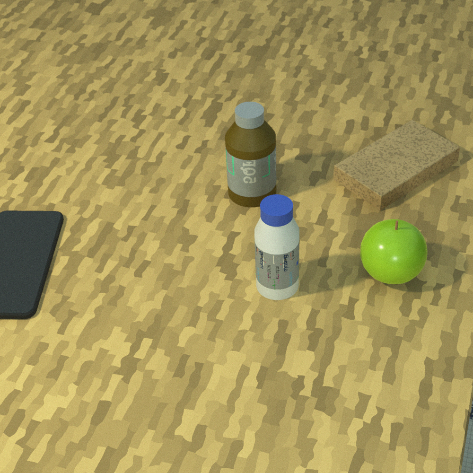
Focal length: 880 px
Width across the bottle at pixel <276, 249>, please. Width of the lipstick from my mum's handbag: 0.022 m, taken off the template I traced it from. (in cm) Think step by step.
Depth ≈ 81.9 cm
Opposite edges: (255, 247), (299, 247)
Span in the image = 299 − 255 = 44 px
True span = depth × span in the image ÷ focal length = 81.9 × 44 ÷ 880 = 4.1 cm
